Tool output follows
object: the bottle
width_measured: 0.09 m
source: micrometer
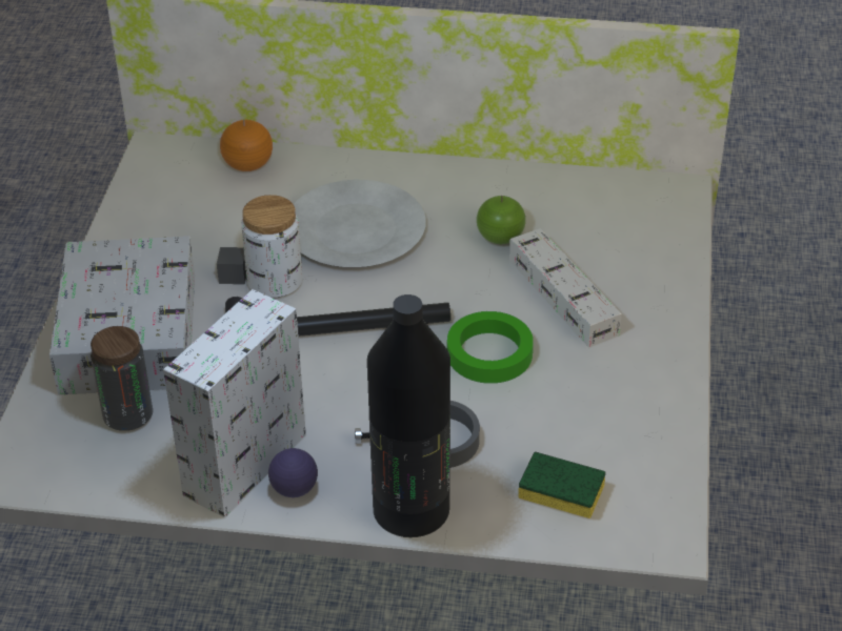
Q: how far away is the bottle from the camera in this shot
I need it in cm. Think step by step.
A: Physical size = 9.0 cm (your figure)
Edge pixels: (369, 415), (449, 415)
Size in pixels = 449 - 369 = 80 px
Focal length ~ 1630 px
Depth = focal length * physical size / size in pixels = 1630 * 9.0 / 80 = 183.4 cm
